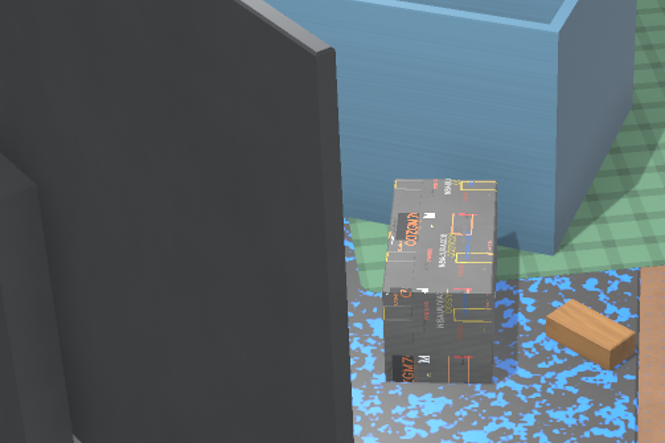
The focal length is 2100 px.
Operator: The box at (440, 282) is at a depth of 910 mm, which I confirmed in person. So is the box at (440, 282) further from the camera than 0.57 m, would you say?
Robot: Yes
